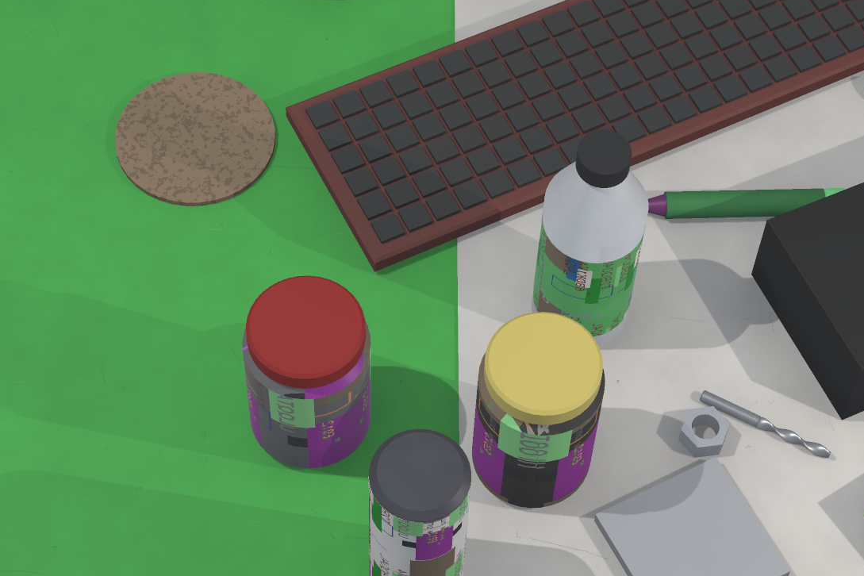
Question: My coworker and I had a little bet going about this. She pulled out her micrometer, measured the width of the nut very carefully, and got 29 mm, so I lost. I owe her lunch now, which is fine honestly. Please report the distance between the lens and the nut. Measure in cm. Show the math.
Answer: Real span ≈ 2.9 cm (given)
Edges: (683, 424), (724, 439)
Apparent span = √((724 - 683)² + (439 - 424)²) = 44 px
Focal length ≈ 2130 px
Distance = focal length · real span / apparent span = 2130 · 2.9 / 44 = 140.4 cm
